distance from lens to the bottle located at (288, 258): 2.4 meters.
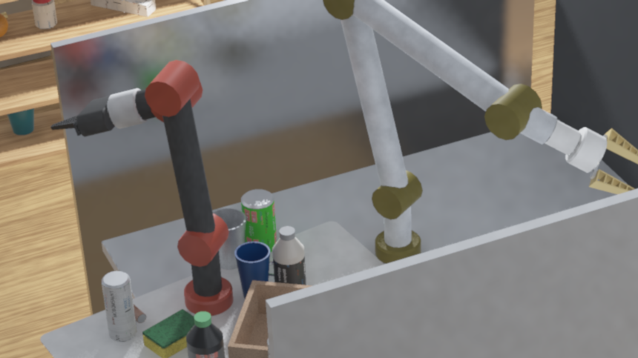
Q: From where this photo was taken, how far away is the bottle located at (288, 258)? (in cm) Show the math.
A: Distance from the camera ≈ 240.0 cm (as stated)
No estimate is needed, so the answer is 240.0 cm.
